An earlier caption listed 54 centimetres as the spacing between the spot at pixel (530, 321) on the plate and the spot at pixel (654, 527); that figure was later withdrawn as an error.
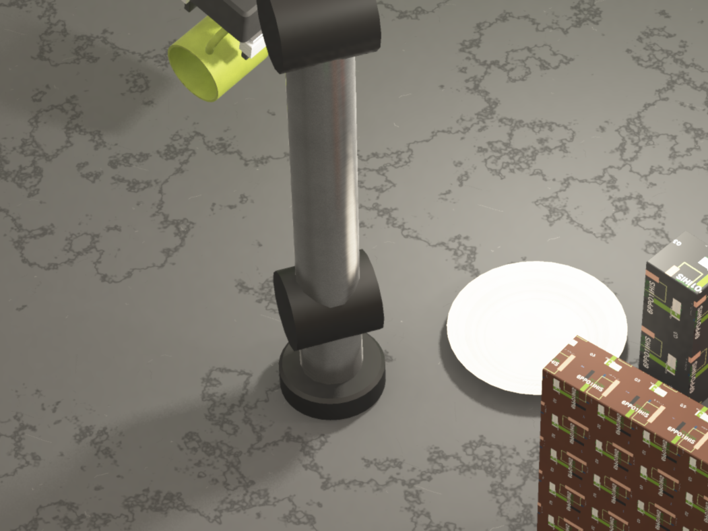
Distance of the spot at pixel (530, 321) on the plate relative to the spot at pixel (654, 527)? My estimate is 43 centimetres.
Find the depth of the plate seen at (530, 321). It's roughly 285 centimetres from the lens.
